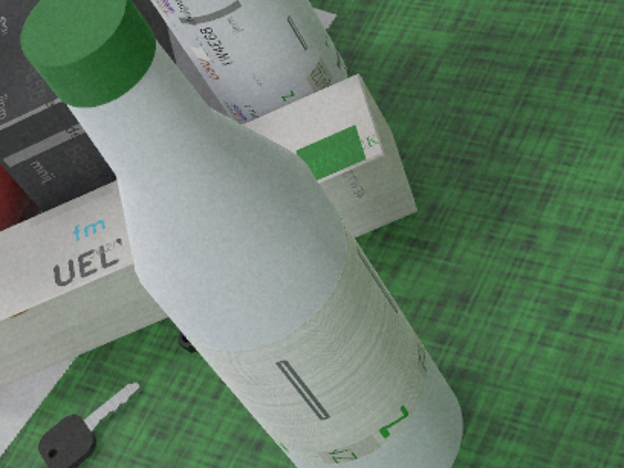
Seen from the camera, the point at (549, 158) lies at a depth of 24.6 inches.
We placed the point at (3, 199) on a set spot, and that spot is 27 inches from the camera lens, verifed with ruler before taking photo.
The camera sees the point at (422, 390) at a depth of 21.4 inches.
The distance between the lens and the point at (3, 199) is 27 inches.
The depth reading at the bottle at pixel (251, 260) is 18.1 inches.
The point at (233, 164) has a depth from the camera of 17.7 inches.
